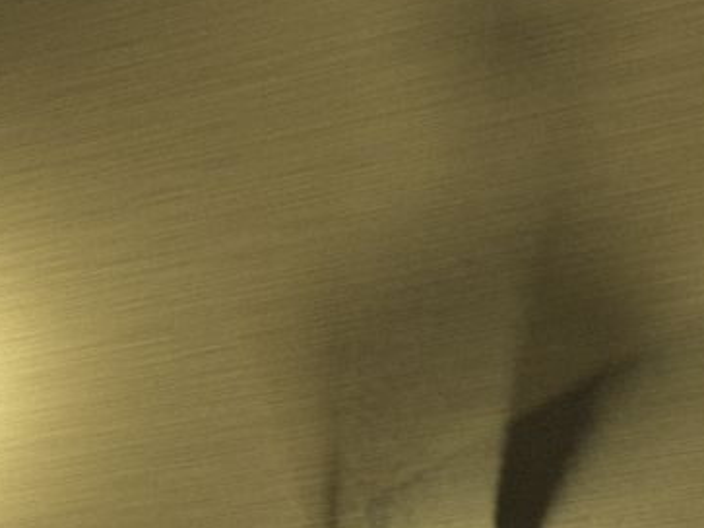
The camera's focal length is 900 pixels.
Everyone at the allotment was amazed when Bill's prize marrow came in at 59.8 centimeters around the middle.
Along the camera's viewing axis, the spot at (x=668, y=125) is 12.9 centimeters out.
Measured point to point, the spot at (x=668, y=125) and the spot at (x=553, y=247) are 2.4 centimeters apart.
